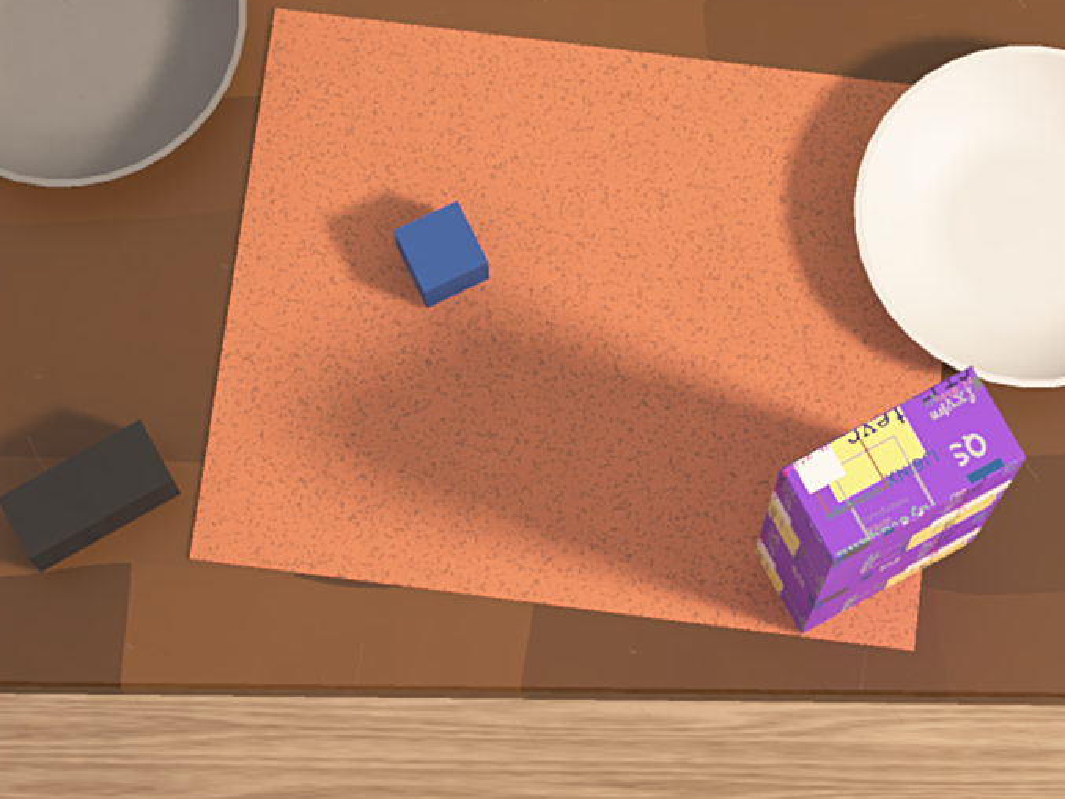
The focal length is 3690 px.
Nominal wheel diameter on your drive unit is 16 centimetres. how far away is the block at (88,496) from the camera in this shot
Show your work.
True size ≈ 6.7 cm
Edges: (18, 535), (159, 457)
Size in the image = sqrt((159 - 18)^2 + (535 - 457)^2) = 161 px
Distance from the camera = focal length * true size / size in the image = 3690 * 6.7 / 161 = 153.6 cm
